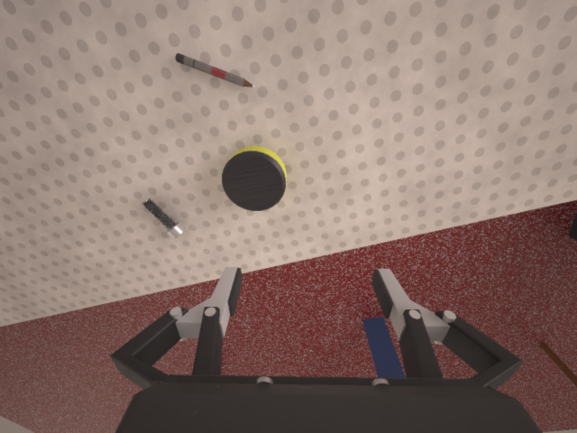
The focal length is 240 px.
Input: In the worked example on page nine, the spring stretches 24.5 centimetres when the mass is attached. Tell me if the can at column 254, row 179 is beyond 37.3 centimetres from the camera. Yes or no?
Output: no
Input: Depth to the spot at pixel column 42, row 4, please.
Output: 25.4 centimetres
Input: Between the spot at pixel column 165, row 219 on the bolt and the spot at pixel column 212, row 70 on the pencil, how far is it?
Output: 21.8 centimetres
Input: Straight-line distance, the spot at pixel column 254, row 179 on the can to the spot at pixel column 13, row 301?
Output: 59.7 centimetres
